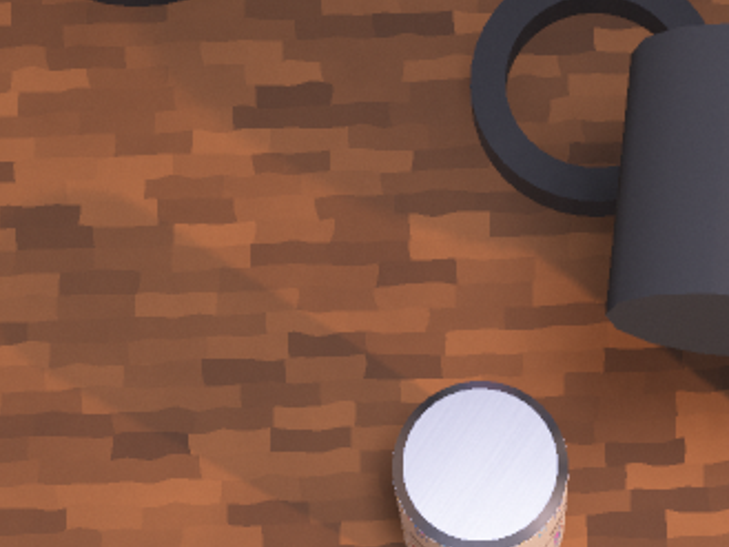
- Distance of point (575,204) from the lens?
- Approximately 1.337 m
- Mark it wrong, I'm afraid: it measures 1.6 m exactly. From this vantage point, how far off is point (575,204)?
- 1.6 m
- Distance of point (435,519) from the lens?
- Approximately 1.434 m
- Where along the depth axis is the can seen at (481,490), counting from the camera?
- Approximately 1.436 m
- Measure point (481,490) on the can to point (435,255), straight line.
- Approximately 0.209 m
